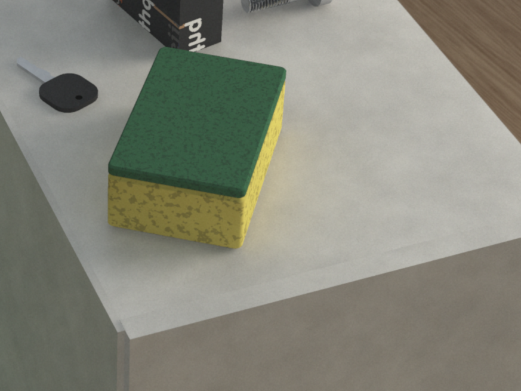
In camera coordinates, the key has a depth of 976 mm.
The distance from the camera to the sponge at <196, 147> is 886 mm.
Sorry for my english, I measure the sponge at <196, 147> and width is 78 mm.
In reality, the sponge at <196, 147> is 78 mm wide.
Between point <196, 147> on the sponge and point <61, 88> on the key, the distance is 121 mm.
